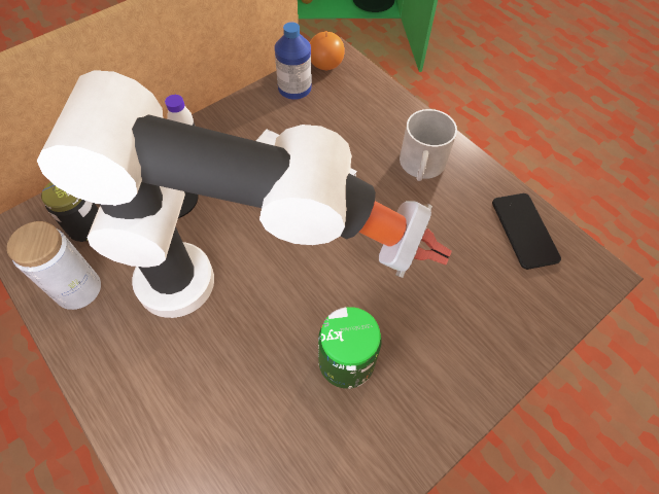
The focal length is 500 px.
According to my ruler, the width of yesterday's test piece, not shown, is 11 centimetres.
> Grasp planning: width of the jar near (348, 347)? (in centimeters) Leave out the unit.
8
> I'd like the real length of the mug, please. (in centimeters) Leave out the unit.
12
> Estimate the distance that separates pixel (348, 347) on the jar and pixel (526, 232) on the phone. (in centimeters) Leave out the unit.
42
